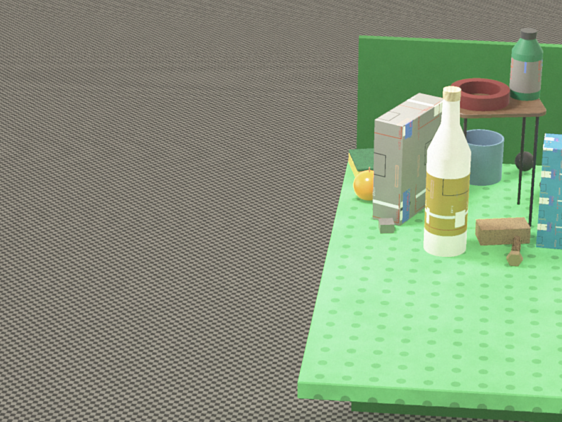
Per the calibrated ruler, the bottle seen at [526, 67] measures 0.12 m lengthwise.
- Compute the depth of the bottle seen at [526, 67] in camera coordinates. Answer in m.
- around 2.51 m
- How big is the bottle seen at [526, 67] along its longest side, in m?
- 0.12 m
